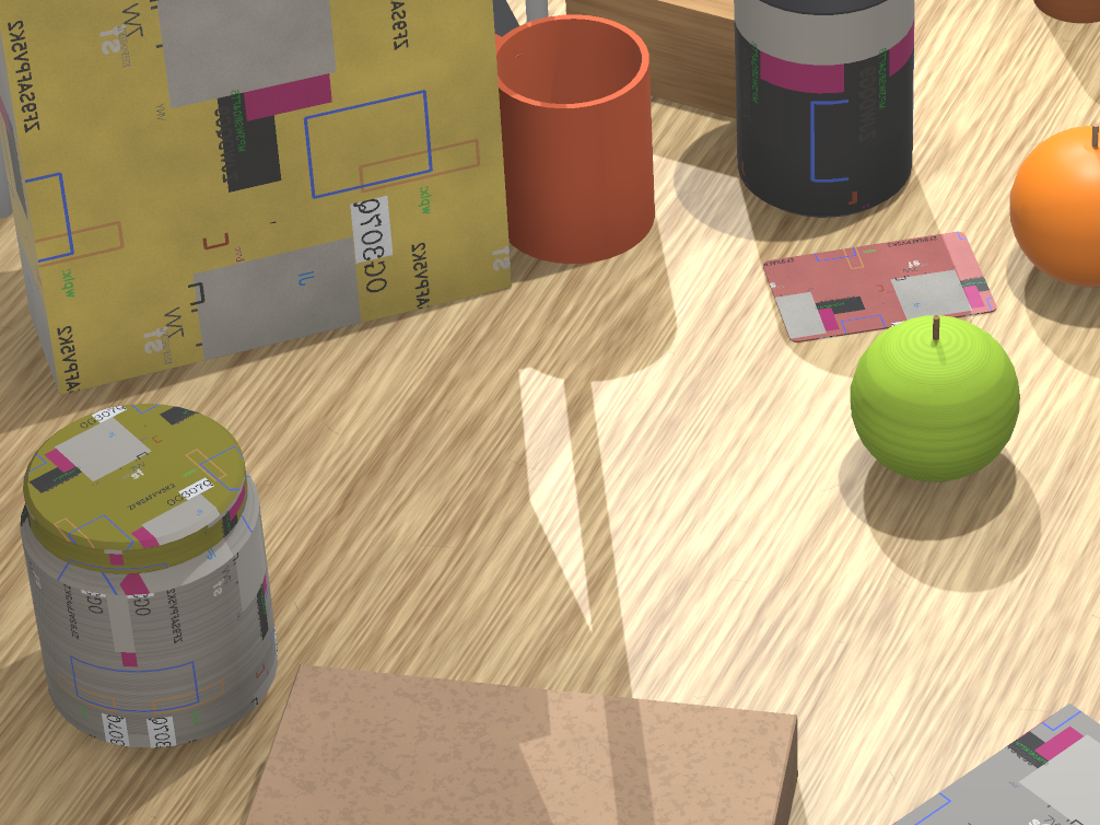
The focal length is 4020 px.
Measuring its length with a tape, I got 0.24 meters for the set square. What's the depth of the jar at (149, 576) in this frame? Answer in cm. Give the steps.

Actual size ≈ 12.3 cm
Edges: (121, 406), (177, 744)
Apparent size = √((177 - 121)² + (744 - 406)²) = 343 px
Distance from the camera = focal length · actual size / apparent size = 4020 · 12.3 / 343 = 144.2 cm
